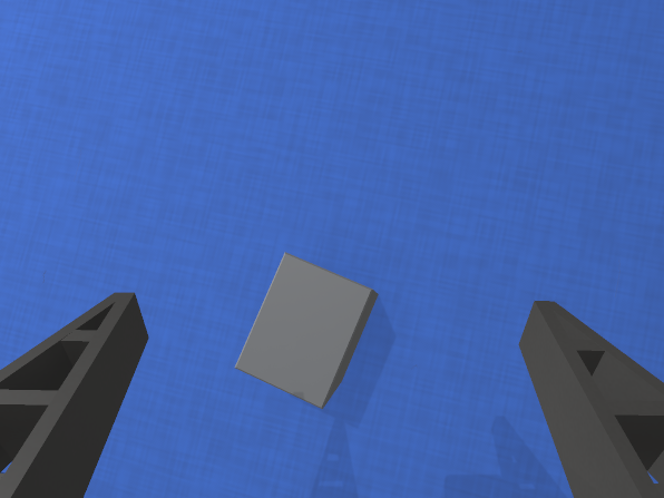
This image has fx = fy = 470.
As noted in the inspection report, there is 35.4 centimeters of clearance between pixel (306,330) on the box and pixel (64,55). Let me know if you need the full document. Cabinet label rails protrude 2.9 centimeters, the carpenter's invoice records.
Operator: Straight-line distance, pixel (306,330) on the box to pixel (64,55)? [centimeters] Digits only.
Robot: 35.4
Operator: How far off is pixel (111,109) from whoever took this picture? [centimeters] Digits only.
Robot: 41.5
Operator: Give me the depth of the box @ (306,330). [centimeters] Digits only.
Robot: 26.7
